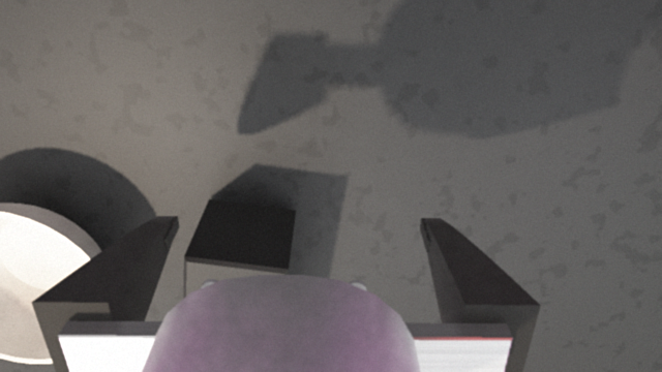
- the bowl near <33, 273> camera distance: 9.8 inches.
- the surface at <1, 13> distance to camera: 7.6 inches.
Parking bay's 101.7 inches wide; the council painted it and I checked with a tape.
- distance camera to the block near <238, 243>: 8.1 inches.
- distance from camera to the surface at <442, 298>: 6.1 inches.
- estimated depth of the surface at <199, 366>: 3.6 inches.
